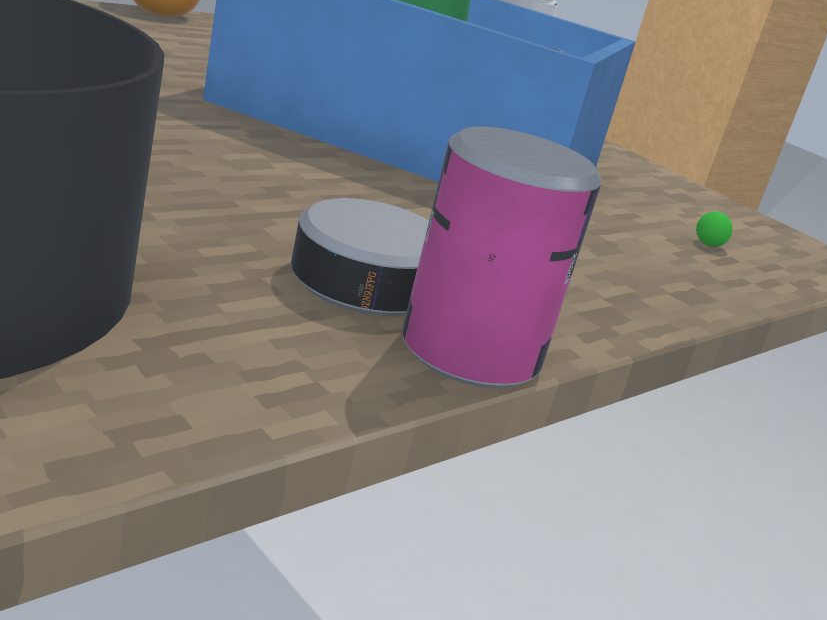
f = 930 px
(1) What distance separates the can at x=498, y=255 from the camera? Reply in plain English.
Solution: It's roughly 41.8 centimeters from the lens.
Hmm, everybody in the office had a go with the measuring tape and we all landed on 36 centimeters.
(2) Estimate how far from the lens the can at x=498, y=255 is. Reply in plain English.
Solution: From what you told me, 36 centimeters.
